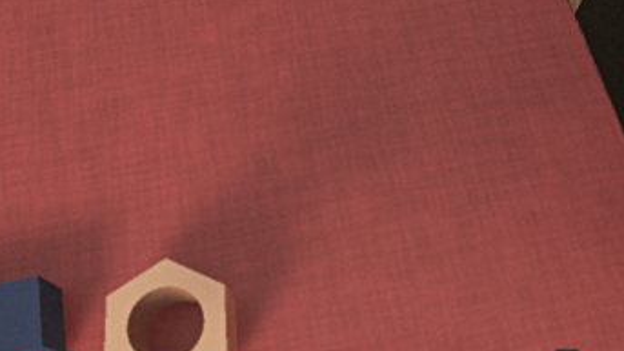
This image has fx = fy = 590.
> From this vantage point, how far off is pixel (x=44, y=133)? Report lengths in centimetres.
20.4cm.
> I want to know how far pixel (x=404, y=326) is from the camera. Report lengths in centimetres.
16.9cm.
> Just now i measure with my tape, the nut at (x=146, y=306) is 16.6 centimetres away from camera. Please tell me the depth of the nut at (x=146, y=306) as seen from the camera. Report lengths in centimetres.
16.6cm.
